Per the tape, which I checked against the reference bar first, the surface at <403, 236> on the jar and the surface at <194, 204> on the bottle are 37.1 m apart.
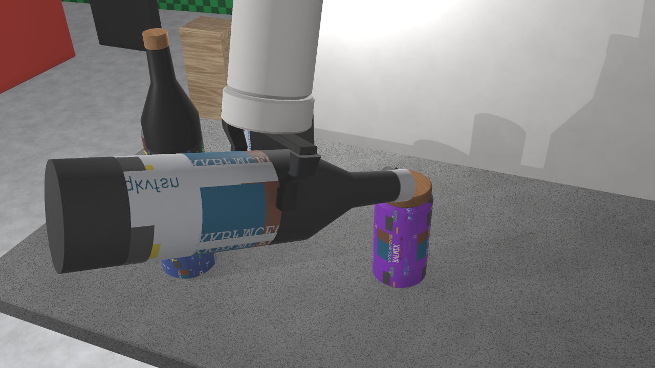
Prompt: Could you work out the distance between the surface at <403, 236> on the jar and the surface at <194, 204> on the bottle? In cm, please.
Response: That 37.1 m doesn't fit this picture. I'd estimate 37.1 centimetres.

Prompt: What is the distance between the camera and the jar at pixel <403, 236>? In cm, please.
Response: 72.6 centimetres

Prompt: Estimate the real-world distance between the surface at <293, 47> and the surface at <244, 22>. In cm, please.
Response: 3.7 centimetres

